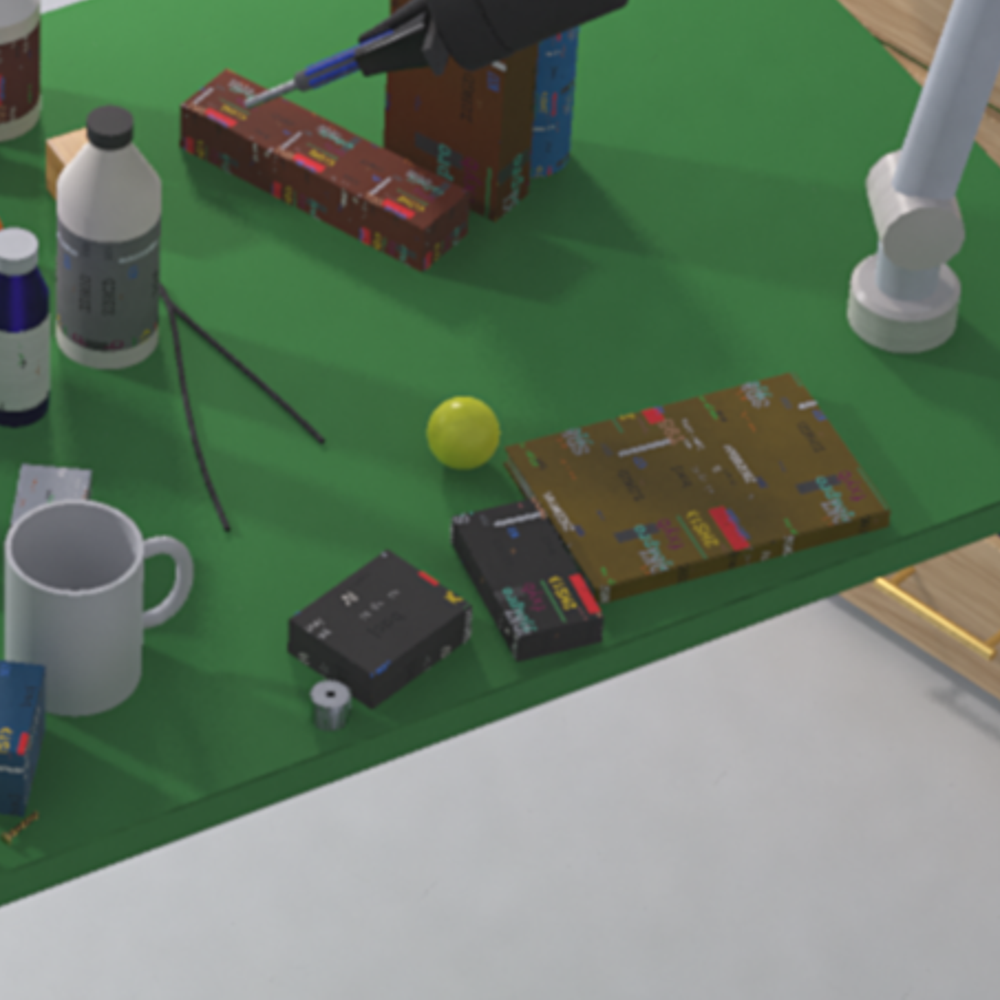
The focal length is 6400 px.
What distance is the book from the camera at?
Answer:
Maybe 4.06m.
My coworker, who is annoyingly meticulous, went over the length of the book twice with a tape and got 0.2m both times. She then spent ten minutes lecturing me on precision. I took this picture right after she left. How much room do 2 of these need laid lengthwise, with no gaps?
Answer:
It works out to 0.4m.
